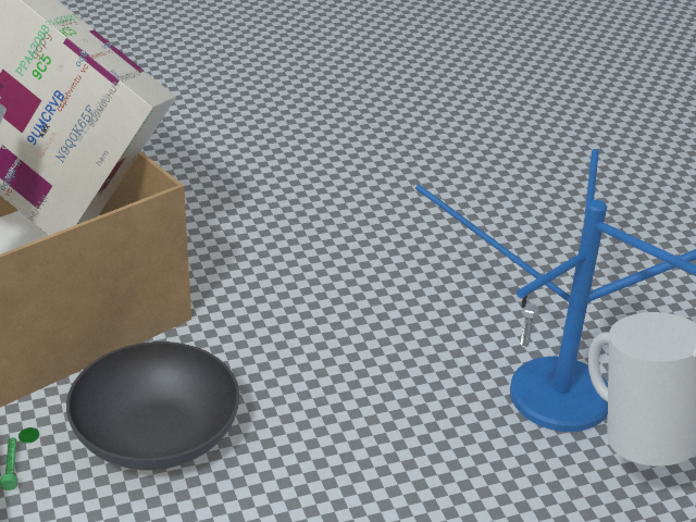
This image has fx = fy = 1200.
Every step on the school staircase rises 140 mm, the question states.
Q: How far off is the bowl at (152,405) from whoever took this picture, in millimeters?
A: 1159
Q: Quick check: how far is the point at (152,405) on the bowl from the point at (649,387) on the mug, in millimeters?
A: 473
